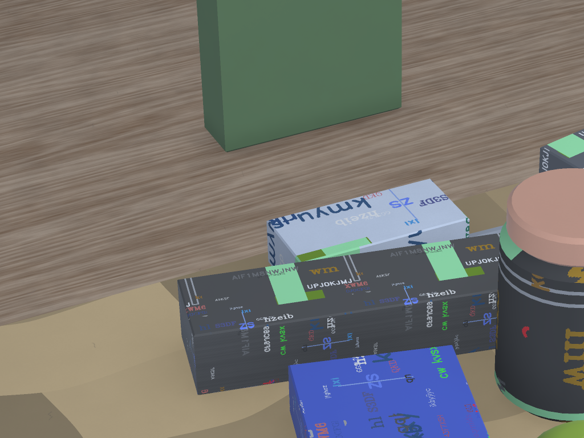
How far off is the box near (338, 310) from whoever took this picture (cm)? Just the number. 85.1
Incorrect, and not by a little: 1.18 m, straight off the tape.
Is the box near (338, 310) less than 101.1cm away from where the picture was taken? no
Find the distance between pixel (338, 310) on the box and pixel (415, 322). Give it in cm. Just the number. 5.3
